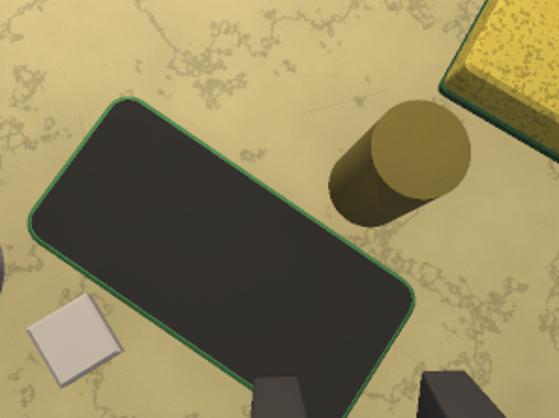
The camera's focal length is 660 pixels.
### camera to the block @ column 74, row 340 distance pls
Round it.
9 inches.

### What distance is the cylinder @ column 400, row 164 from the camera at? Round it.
9 inches.

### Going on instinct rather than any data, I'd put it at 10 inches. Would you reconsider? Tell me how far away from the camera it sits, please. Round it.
9 inches.

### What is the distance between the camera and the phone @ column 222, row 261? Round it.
10 inches.

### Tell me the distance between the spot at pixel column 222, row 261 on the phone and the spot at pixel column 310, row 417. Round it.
3 inches.

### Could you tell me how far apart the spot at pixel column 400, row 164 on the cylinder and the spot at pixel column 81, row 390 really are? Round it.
6 inches.

